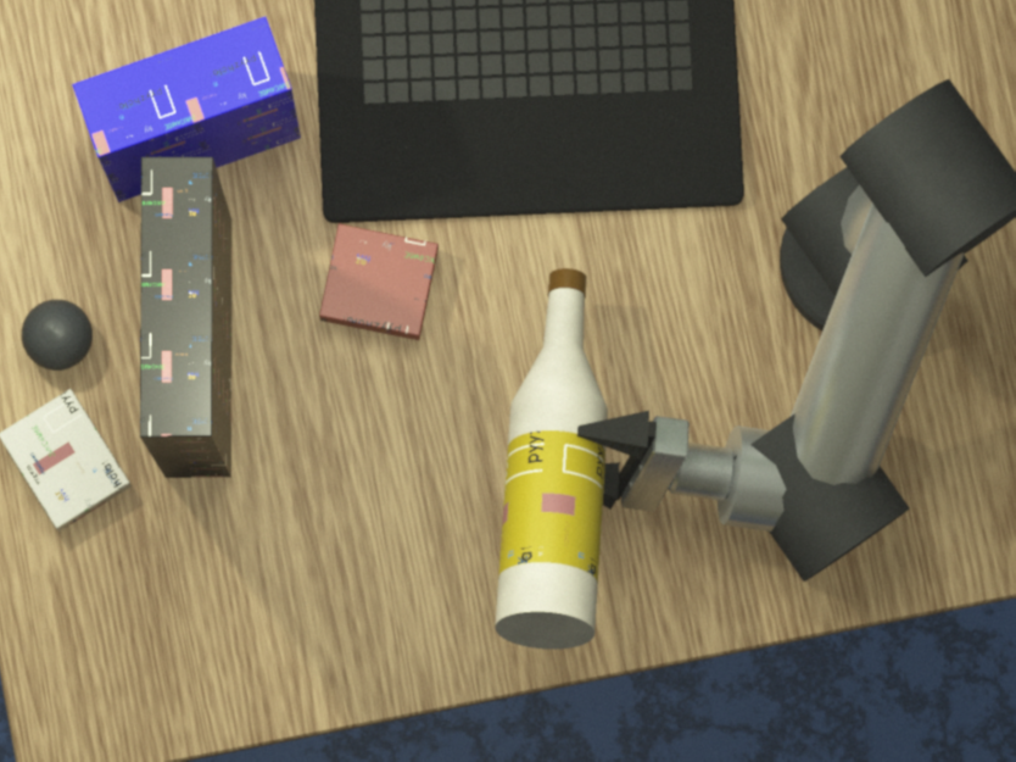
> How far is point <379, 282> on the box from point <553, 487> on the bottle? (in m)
approx. 0.25 meters
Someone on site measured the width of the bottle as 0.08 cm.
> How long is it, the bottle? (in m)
approx. 0.31 meters
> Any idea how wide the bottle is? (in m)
0.08 cm can't be right. It looks like about 0.08 meters.
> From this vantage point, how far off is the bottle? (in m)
approx. 3.28 meters
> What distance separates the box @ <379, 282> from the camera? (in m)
approx. 3.42 meters
